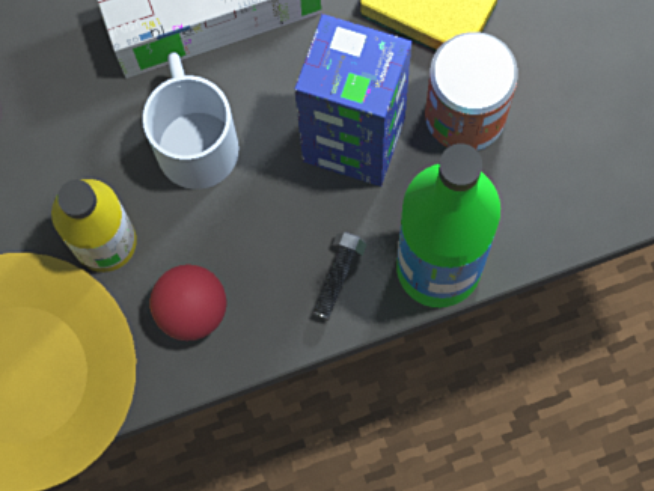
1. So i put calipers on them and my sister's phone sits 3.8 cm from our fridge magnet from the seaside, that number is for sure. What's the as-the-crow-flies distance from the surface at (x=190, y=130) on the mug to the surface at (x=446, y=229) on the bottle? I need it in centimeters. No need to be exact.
34
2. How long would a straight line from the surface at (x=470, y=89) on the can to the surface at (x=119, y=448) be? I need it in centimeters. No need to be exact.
95
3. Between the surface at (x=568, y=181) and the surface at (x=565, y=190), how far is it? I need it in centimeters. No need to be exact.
1
